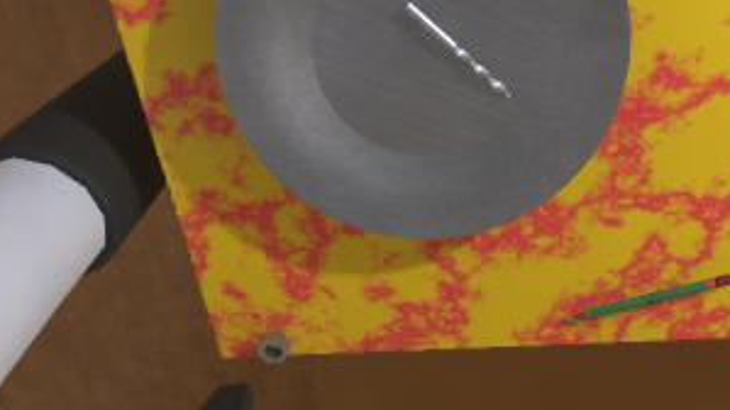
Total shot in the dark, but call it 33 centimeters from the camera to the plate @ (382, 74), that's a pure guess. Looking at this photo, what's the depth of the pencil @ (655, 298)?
40.3 centimeters
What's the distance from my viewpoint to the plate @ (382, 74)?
35.2 centimeters
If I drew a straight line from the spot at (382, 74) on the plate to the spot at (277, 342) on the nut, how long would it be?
20 centimeters
